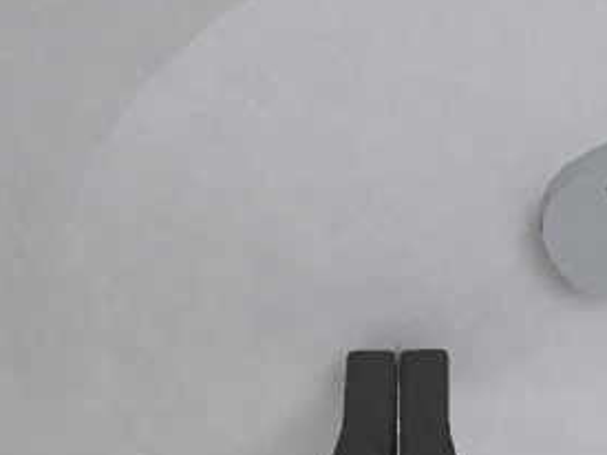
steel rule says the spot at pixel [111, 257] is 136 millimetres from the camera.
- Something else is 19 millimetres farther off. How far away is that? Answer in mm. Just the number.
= 155
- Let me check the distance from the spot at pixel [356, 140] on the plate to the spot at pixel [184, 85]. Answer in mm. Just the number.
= 20
